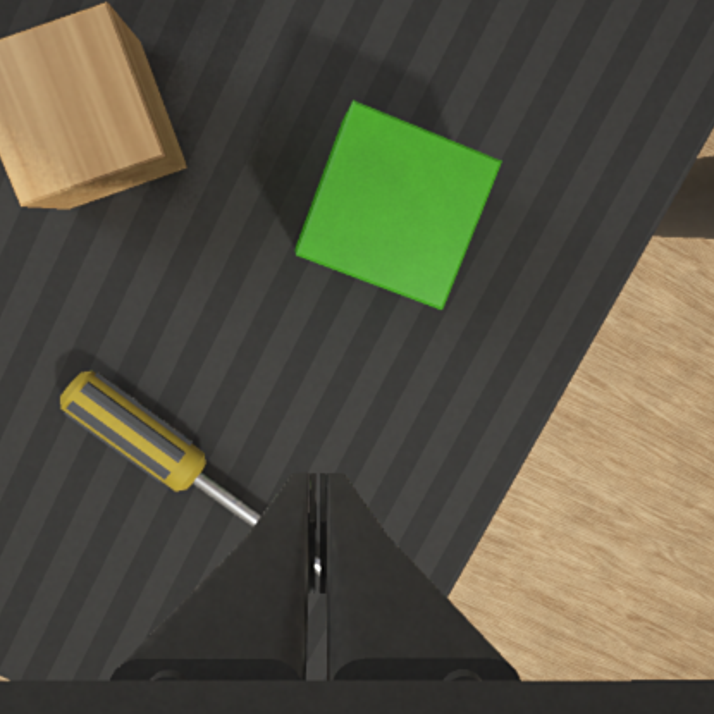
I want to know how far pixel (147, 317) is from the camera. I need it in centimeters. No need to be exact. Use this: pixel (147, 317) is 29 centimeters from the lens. 29 centimeters
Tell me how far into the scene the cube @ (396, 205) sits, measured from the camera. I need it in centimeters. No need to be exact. 24 centimeters
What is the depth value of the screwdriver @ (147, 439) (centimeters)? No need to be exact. 28 centimeters
